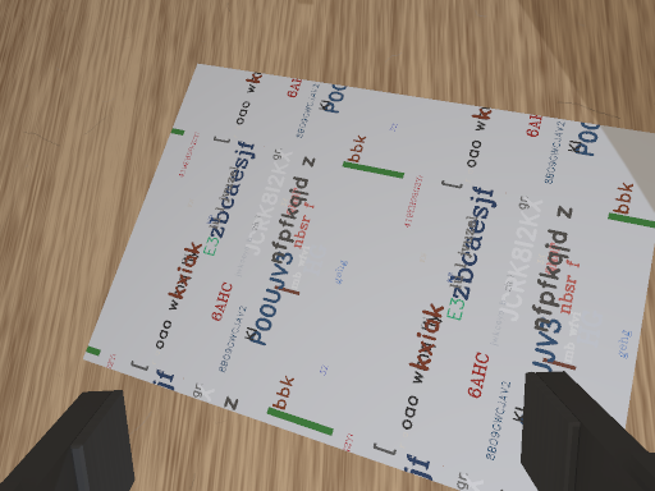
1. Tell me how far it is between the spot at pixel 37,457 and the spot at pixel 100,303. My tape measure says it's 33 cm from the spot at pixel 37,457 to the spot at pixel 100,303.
33 cm
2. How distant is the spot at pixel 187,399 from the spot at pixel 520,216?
roughly 28.1 cm
